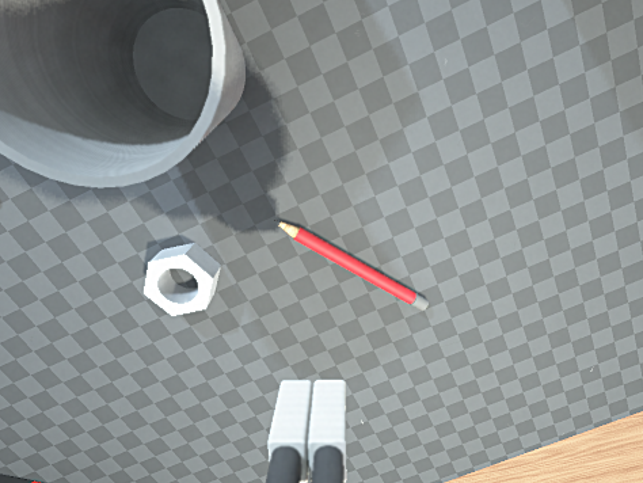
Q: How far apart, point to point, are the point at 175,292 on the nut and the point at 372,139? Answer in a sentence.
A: A string stretched from the point at 175,292 on the nut to the point at 372,139 would measure 13.4cm.
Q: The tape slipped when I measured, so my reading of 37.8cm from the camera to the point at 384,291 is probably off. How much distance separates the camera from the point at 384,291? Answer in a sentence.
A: Relative to the camera, the point at 384,291 sits at a depth of 21.6cm.
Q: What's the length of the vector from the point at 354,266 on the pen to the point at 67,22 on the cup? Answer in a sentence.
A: Measured in 3D, the distance from the point at 354,266 on the pen to the point at 67,22 on the cup is 15.5cm.
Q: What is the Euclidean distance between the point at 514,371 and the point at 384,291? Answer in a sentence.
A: Going straight from the point at 514,371 to the point at 384,291 covers 10.9cm.
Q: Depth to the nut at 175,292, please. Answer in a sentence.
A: The distance between the lens and the nut at 175,292 is 20.8cm.
